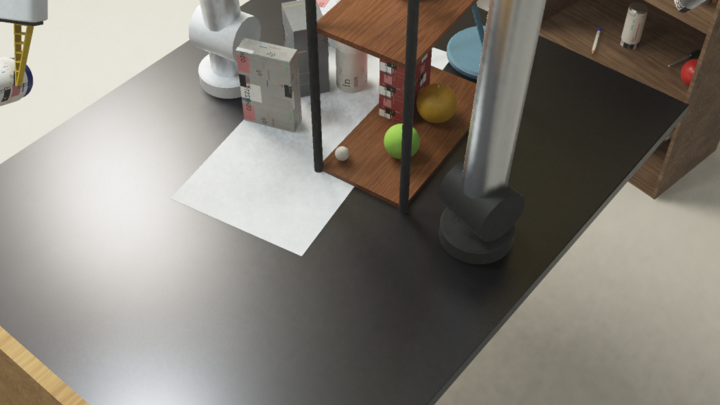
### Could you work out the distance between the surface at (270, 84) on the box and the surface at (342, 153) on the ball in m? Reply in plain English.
0.18 m

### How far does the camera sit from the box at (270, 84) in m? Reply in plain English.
It's 1.68 m away.

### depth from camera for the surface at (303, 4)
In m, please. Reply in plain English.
I'd say 1.75 m.

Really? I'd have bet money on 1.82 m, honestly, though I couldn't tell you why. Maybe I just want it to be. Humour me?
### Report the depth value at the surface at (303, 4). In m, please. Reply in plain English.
Somewhere near 1.75 m.

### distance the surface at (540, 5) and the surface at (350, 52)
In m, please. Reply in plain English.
~0.6 m

